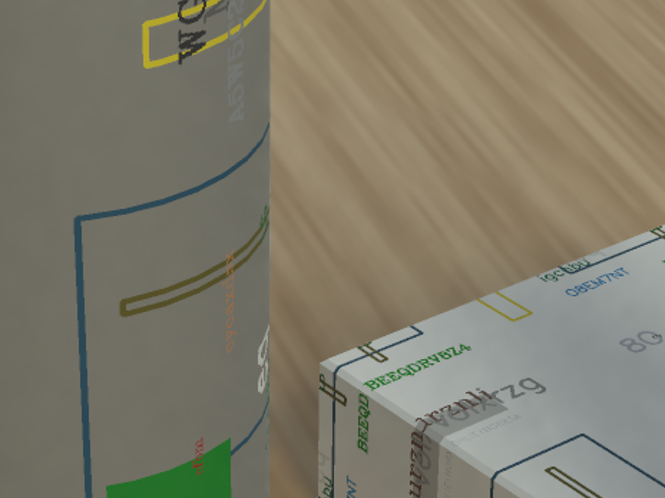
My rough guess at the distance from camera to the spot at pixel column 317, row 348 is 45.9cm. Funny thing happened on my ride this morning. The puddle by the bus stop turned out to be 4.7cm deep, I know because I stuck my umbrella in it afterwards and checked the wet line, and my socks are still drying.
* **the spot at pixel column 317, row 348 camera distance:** 41.7cm
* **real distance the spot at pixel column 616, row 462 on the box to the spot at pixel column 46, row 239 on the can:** 10.2cm
